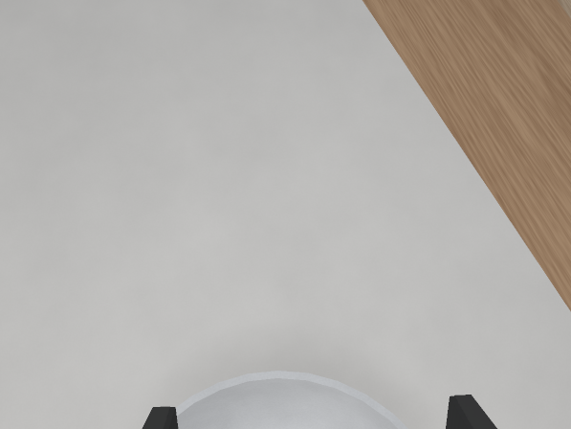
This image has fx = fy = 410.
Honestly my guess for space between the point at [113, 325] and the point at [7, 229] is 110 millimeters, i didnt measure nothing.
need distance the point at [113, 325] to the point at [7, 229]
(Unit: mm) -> around 87 mm
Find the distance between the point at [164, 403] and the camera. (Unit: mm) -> around 215 mm
